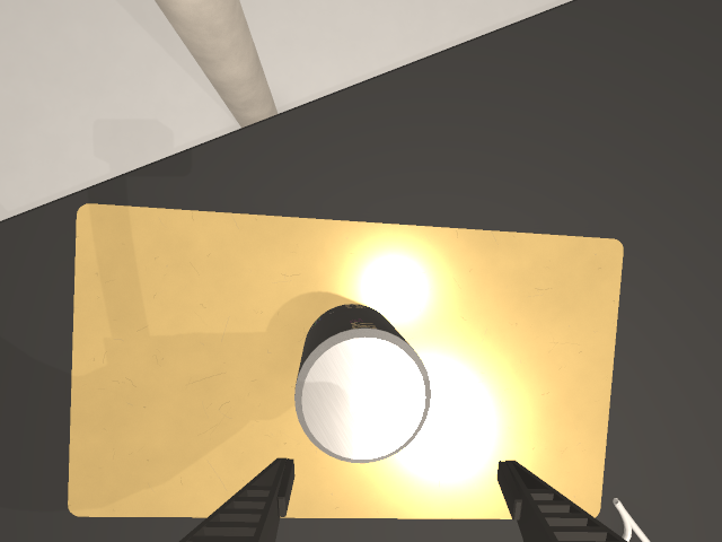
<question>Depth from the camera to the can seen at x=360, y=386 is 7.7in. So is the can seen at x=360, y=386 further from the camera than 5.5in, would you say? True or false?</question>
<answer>True</answer>
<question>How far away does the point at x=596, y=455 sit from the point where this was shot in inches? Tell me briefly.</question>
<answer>12.2in.</answer>
